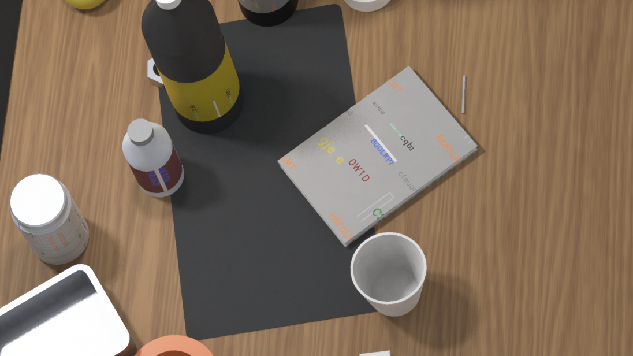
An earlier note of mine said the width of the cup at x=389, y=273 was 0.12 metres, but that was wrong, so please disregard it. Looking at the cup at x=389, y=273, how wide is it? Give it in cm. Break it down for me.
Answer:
Distance from the camera ≈ 277.1 cm
Opposite edges: (362, 242), (419, 299)
Size in the image = sqrt((419 - 362)^2 + (299 - 242)^2) = 81 px
Focal length ≈ 2370 px
Physical size = distance from the camera * size in the image / focal length = 277.1 * 81 / 2370 = 9.5 cm
